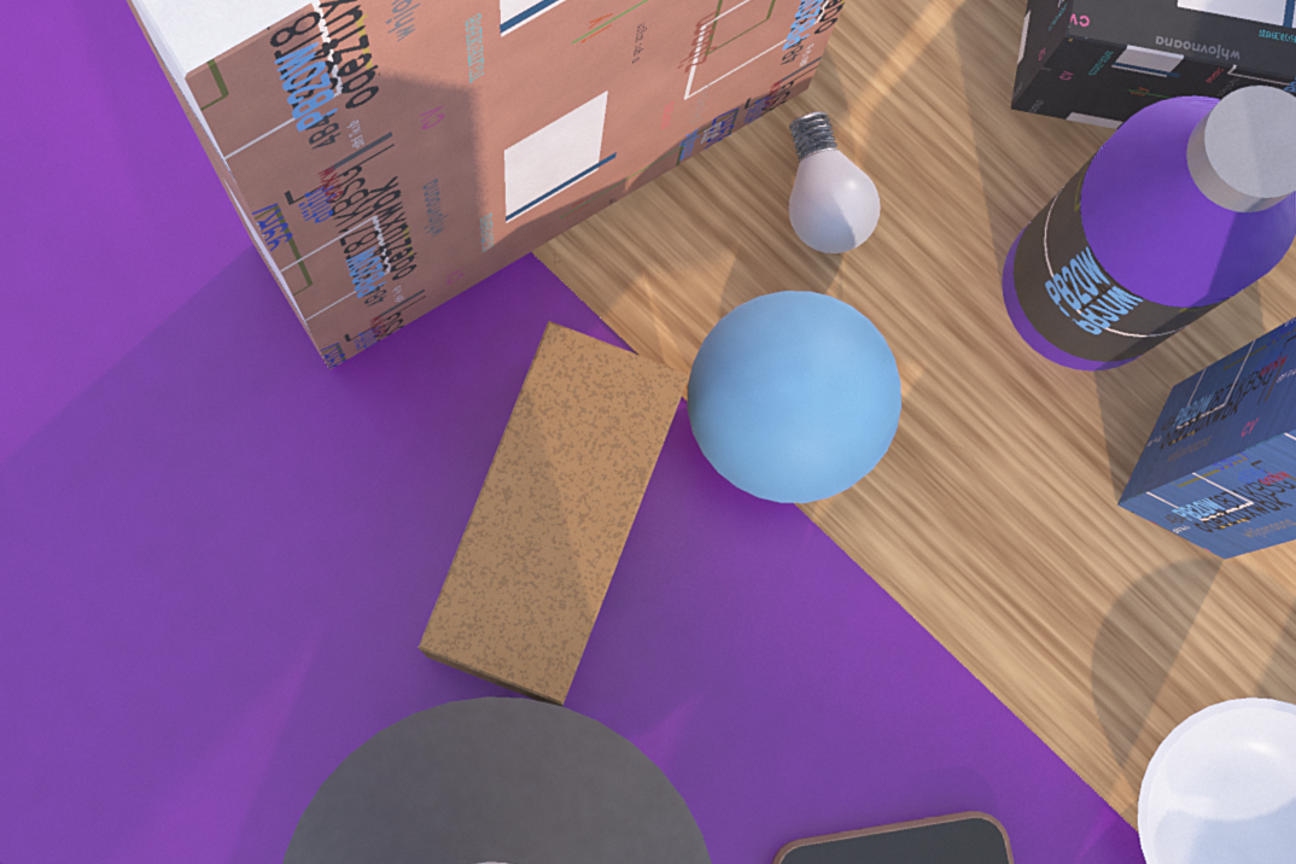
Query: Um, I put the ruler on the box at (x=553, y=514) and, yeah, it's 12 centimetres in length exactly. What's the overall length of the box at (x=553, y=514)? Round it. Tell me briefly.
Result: 12 centimetres end to end.
